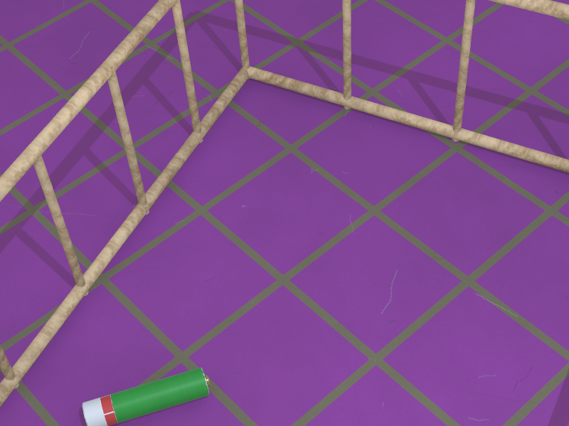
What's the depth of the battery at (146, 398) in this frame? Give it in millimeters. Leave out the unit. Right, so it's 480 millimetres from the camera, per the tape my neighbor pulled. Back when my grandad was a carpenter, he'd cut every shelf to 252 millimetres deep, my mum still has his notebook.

480

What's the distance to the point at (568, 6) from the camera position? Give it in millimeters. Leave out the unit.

497

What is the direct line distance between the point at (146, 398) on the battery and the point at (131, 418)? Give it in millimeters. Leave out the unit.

13

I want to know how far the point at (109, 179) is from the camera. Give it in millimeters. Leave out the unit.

594

